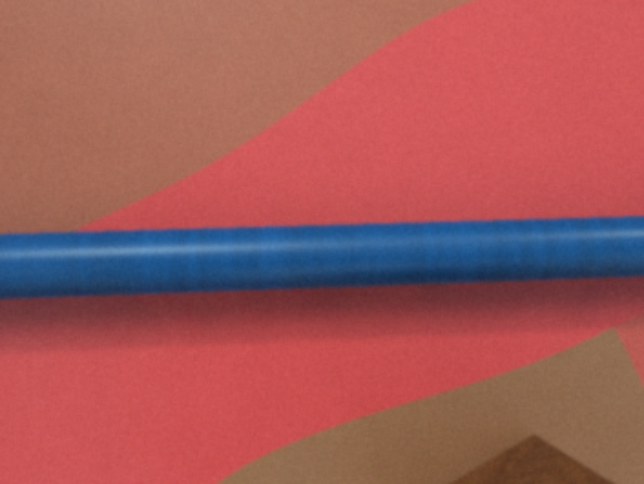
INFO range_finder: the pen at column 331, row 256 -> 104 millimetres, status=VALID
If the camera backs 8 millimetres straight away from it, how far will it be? 112 millimetres
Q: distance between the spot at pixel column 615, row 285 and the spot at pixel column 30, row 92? Approximately 91 millimetres
